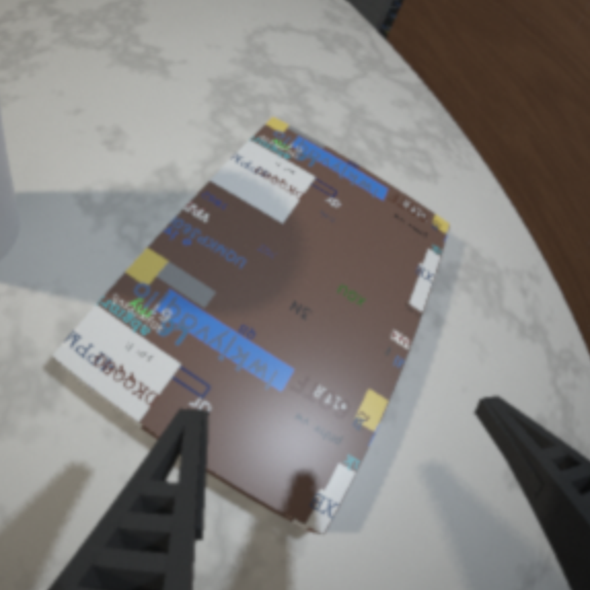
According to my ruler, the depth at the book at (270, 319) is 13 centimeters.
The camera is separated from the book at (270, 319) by 13 centimeters.
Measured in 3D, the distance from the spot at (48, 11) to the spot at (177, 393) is 26 centimeters.
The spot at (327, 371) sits 13 centimeters from the camera.
